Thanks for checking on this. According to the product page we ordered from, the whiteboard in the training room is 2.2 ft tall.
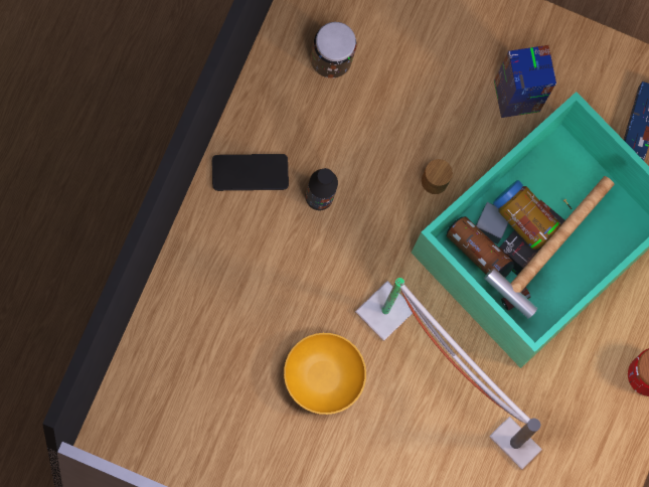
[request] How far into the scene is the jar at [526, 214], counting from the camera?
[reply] ~15.5 ft.
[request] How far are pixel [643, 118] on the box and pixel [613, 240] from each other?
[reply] ~0.8 ft.
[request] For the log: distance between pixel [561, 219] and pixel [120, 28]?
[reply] ~4.1 ft.
